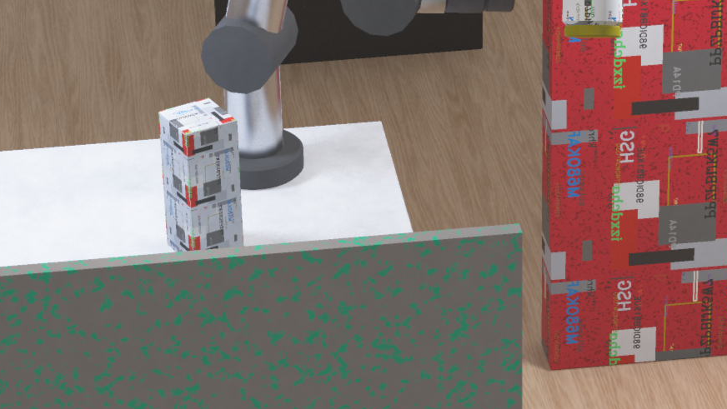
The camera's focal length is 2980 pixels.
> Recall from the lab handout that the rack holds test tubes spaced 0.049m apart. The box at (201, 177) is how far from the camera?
Approximately 3.85m.
